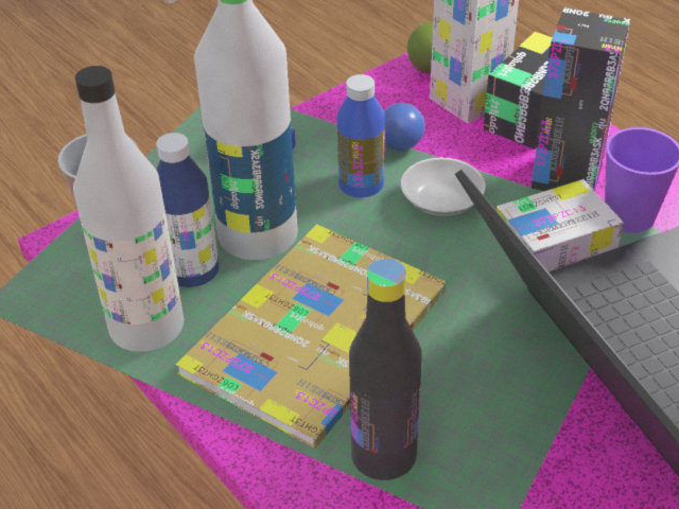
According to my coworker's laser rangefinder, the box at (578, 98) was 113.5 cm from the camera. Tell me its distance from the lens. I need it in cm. 113.5 centimeters
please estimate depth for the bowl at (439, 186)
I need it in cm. 124 centimeters
